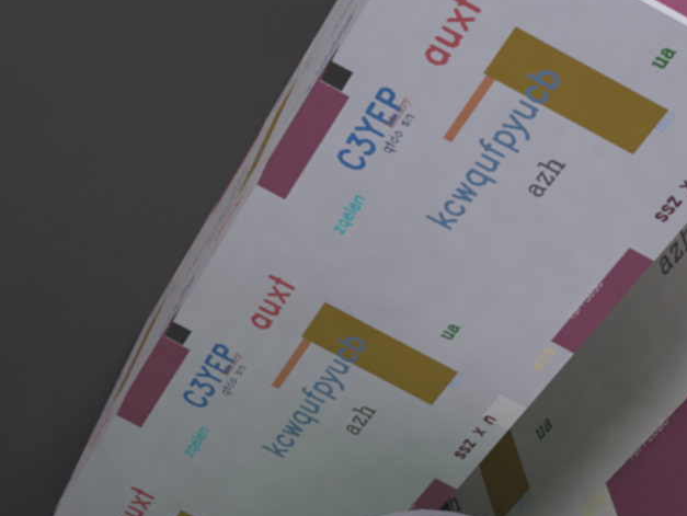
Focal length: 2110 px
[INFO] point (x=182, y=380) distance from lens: 17.5 inches
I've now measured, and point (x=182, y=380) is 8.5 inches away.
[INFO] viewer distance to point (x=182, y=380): 8.5 inches
